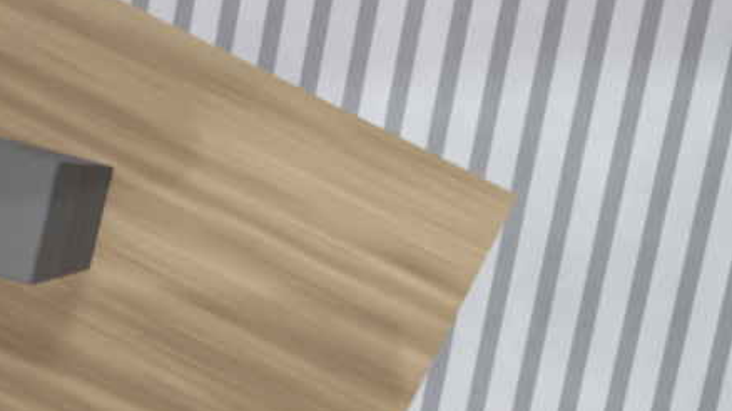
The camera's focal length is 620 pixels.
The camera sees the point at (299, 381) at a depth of 13 cm.
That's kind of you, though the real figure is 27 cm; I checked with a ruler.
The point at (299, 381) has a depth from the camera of 27 cm.
